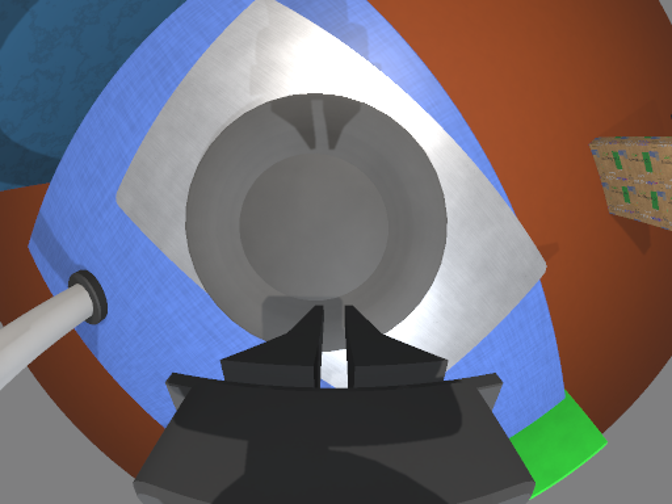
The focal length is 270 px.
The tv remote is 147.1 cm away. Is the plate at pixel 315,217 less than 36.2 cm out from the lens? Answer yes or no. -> yes
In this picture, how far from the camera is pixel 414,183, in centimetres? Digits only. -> 25
